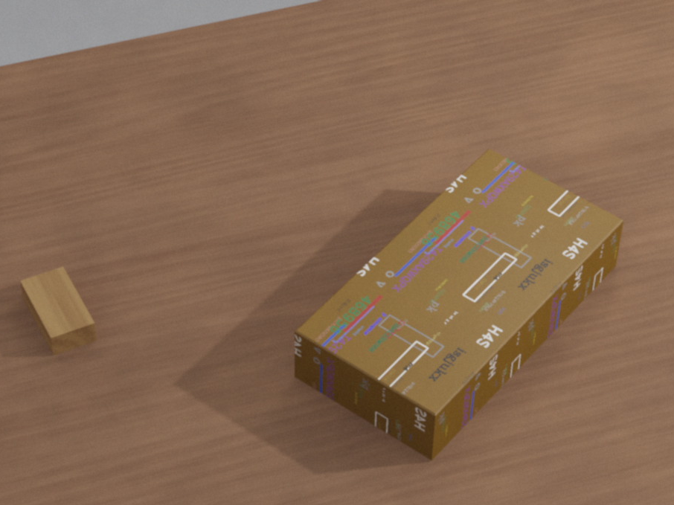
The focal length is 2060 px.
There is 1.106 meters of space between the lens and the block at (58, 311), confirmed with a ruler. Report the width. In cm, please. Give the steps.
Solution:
Distance: about 110.6 cm (from the question)
Endpoints: (35, 322), (80, 298)
Size in pixels = sqrt((80 - 35)^2 + (322 - 298)^2) = 51 px
Physical size = distance * size in pixels / focal length = 110.6 * 51 / 2060 = 2.7 cm
